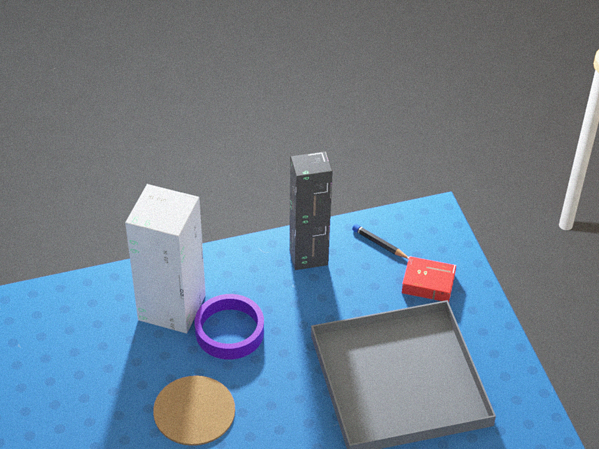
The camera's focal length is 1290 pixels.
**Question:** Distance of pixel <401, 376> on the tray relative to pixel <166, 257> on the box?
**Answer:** They're about 0.34 m apart.

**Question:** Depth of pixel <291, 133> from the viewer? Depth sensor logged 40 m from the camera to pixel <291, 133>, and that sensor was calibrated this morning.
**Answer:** About 2.94 m, going by the photo. Is 40 m a typo?

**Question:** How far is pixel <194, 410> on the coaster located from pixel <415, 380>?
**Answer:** It comes to 0.29 m.

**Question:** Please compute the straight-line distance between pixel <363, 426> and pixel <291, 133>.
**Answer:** Around 1.4 m.

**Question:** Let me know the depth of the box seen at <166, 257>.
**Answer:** It's roughly 1.62 m from the lens.

